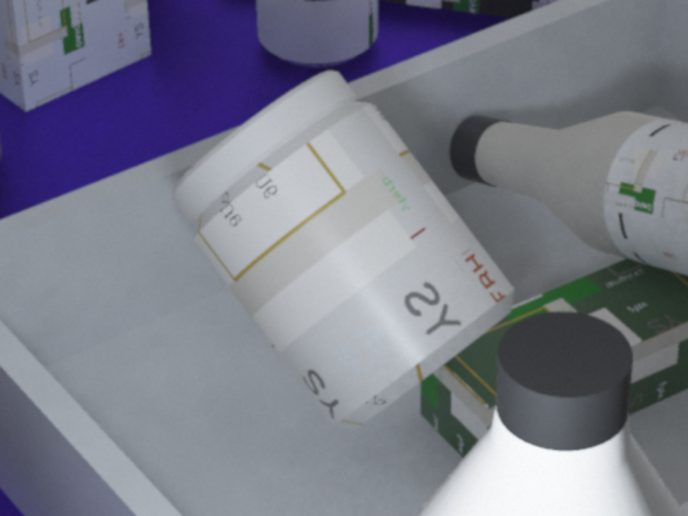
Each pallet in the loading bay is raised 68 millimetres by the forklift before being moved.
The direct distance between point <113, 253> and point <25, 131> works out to 175 millimetres.
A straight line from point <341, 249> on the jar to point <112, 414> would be 163 millimetres long.
